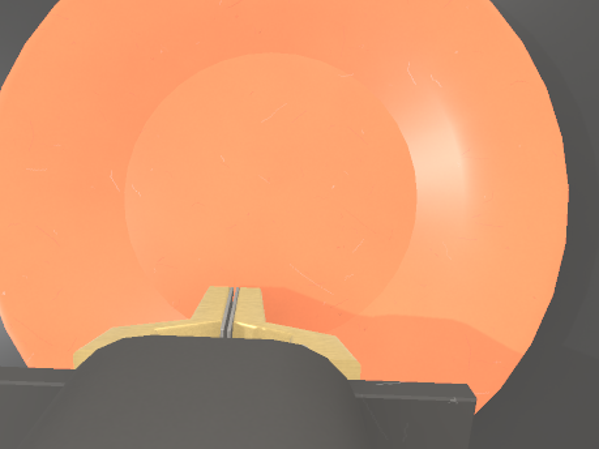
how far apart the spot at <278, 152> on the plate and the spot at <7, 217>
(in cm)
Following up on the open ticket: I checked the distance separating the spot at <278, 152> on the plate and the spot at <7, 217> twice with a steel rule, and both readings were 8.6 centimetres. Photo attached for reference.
8.6 centimetres
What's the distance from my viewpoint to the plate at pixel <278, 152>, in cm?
roughly 15.5 centimetres
